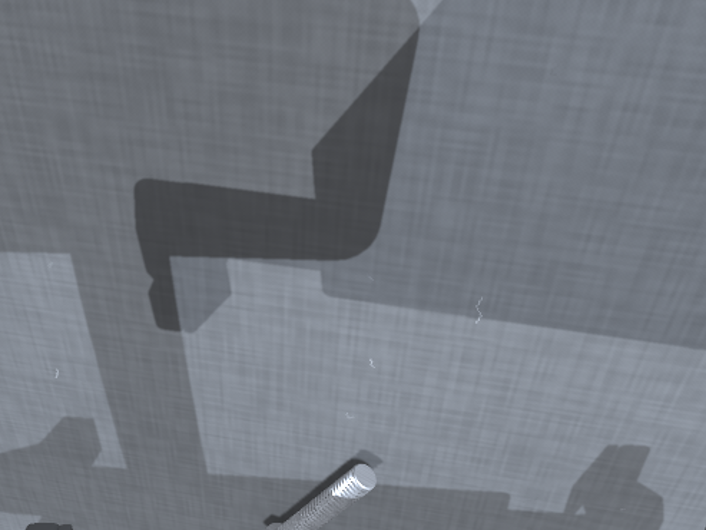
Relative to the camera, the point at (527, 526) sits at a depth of 16.1 cm.
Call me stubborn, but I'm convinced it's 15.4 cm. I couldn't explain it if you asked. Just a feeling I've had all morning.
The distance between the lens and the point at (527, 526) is 16.1 cm.
